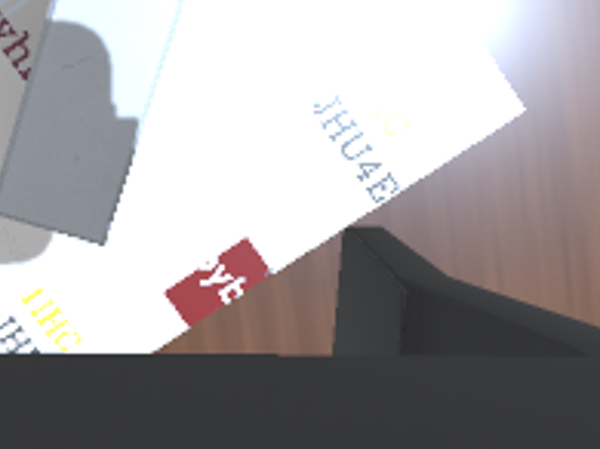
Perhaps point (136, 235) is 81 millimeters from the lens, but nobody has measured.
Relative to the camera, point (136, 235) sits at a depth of 224 millimeters.
